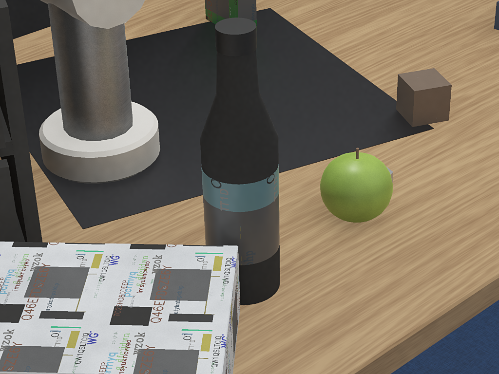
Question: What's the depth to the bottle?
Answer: 84.2 cm

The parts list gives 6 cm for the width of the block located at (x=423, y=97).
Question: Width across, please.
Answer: 6 cm

